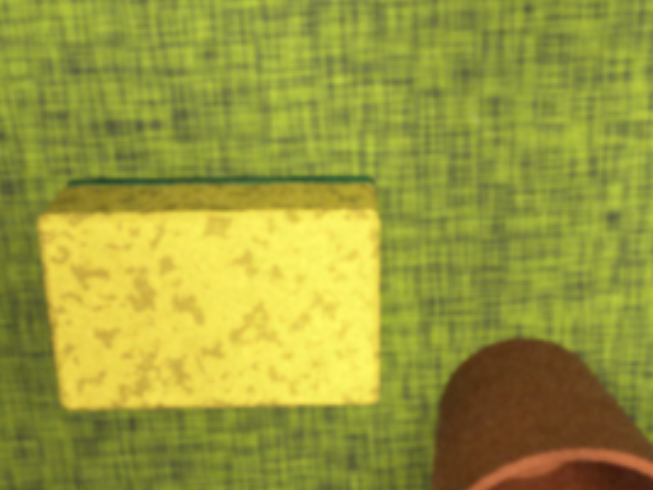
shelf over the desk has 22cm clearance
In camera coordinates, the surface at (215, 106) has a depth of 30.7cm.
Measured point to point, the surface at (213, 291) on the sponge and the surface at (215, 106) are 5.6cm apart.
